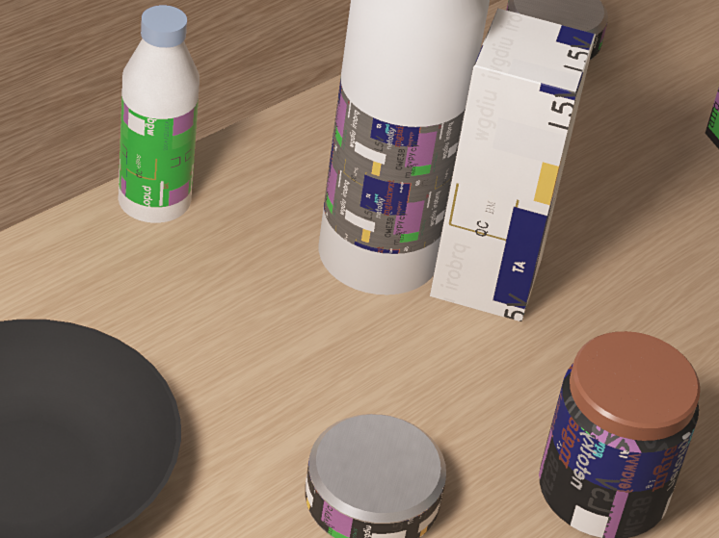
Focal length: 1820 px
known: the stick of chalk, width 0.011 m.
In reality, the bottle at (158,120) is 0.051 m wide.
